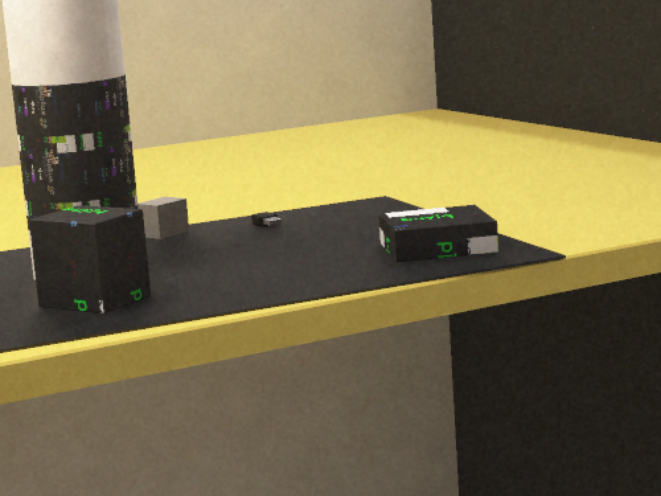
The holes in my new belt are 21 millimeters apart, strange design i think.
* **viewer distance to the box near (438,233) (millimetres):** 1197
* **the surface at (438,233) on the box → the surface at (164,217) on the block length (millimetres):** 278
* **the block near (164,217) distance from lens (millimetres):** 1355
